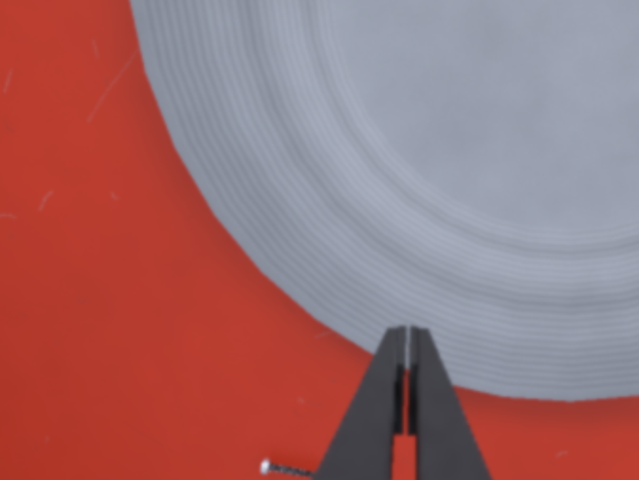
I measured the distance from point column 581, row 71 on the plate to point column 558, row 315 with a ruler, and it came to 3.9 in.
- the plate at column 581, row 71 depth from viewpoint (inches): 10.1
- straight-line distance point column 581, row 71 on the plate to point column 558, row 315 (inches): 3.9
